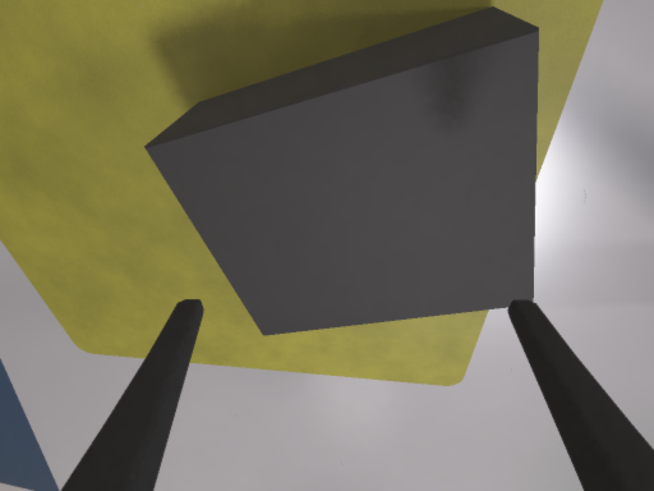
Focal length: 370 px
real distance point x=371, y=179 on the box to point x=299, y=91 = 46 mm
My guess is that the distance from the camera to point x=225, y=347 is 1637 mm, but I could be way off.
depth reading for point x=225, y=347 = 348 mm
